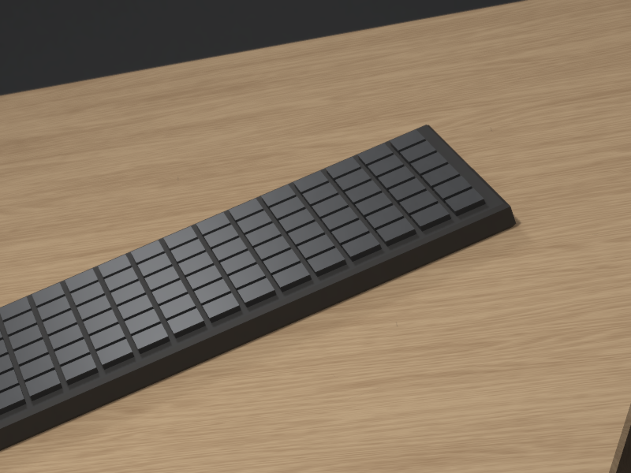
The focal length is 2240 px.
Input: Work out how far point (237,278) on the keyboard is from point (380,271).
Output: About 2.9 inches.
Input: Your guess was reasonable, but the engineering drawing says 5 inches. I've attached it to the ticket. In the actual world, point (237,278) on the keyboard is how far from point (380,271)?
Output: 5 inches.
